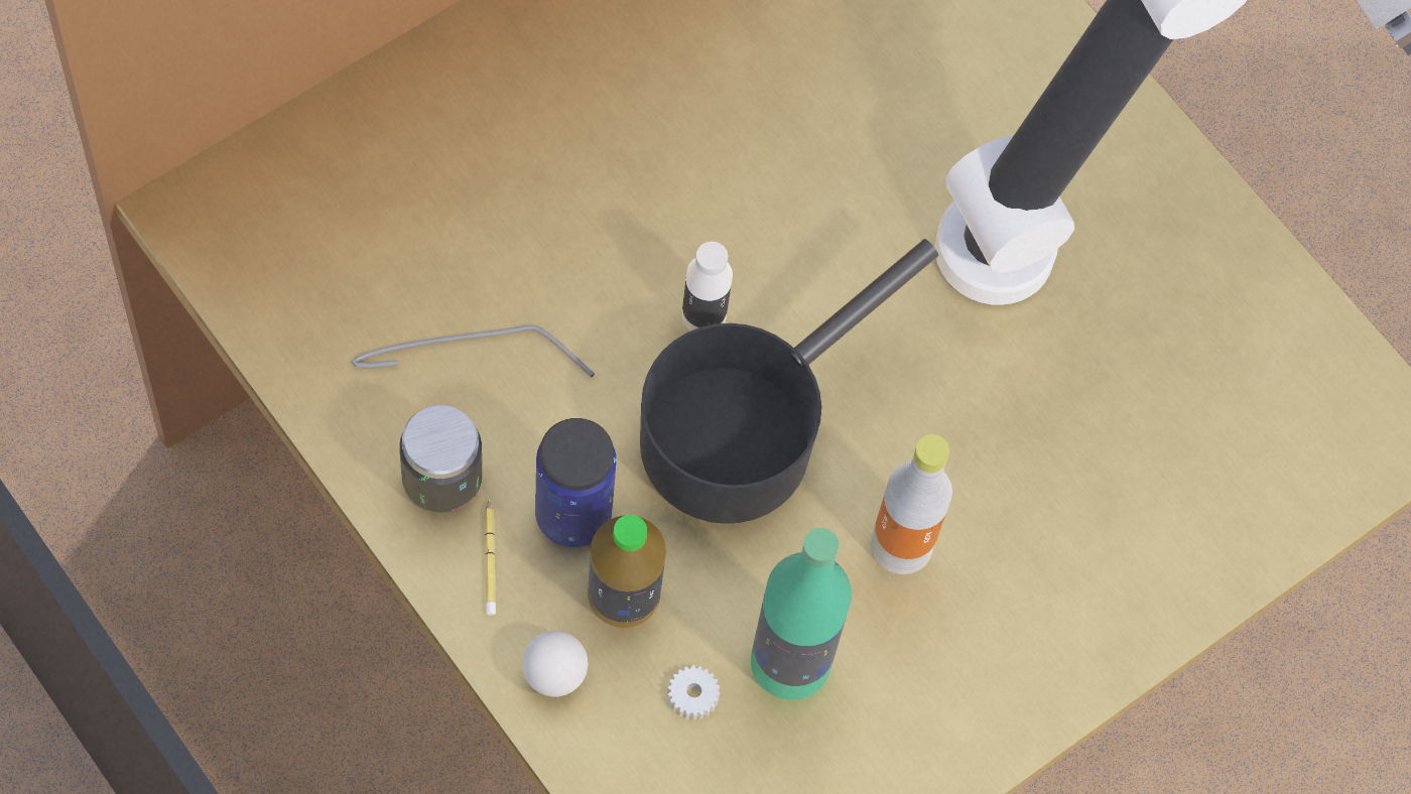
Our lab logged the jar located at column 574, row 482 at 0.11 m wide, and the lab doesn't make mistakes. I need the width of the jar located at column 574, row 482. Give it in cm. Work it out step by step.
Actual span = 11.0 cm (as stated)
No estimate is needed, so the answer is 11.0 cm.
